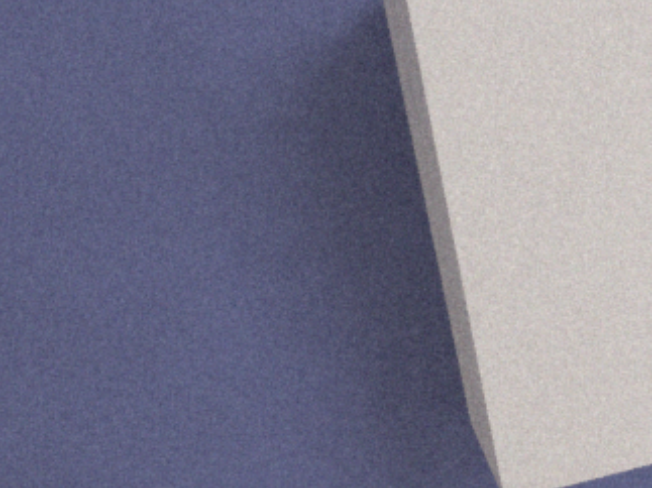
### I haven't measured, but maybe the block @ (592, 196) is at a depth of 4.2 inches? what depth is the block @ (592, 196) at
5.2 inches

